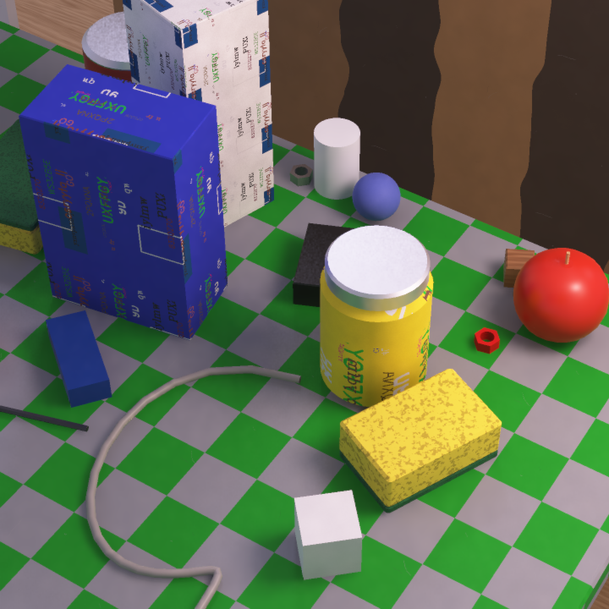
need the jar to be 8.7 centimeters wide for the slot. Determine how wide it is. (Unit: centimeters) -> 7.2
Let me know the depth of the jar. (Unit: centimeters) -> 92.9
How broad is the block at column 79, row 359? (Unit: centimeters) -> 2.9
